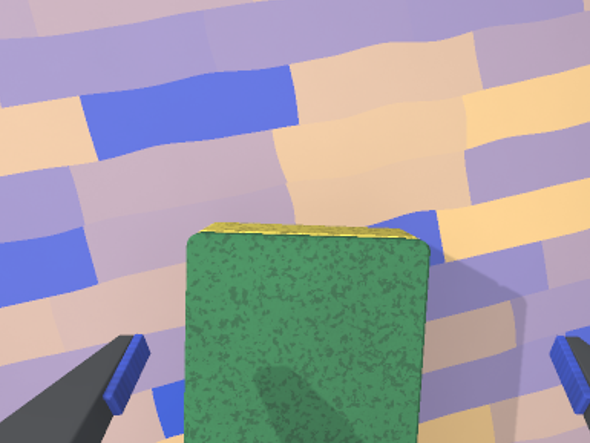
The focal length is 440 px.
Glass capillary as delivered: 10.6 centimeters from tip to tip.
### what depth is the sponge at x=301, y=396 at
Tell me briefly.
Estimated at 13 centimeters.

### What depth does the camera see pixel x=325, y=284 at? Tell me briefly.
Pixel x=325, y=284 sits about 12.7 centimeters away.

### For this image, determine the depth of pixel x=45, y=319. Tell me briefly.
Somewhere near 16.2 centimeters.

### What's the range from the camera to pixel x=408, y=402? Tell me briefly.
The depth is 13 centimeters.

